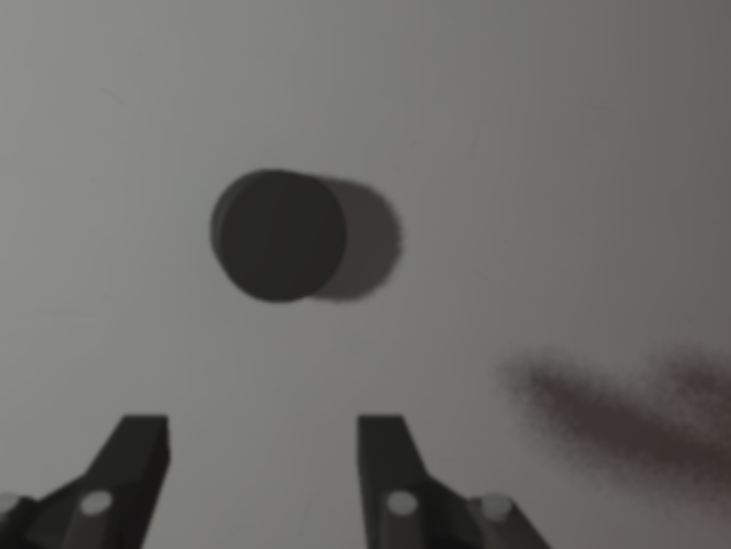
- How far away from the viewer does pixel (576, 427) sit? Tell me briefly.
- Measured from the camera, pixel (576, 427) is 32.1 centimetres away.
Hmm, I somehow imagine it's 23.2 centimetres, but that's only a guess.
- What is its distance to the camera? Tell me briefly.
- The camera sees pixel (576, 427) at a depth of 32.1 centimetres.
